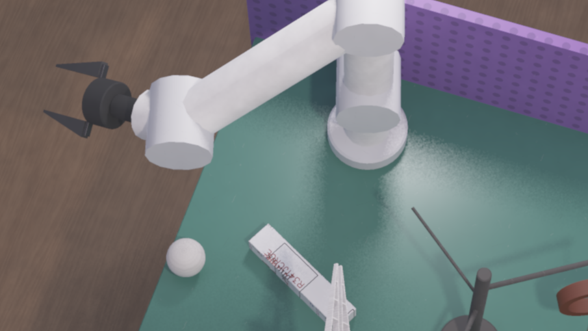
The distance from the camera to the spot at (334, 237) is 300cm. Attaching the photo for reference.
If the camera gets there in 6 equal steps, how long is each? 50cm
